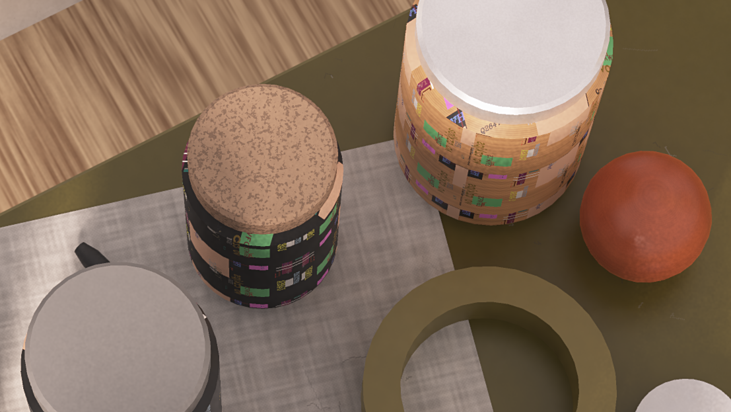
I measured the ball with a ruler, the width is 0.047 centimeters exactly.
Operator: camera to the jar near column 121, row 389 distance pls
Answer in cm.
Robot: Around 102.5 centimeters.
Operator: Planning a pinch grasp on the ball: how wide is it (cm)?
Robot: I think there's been a mix-up: it looks like 5.6 centimeters, not 0.047 centimeters.
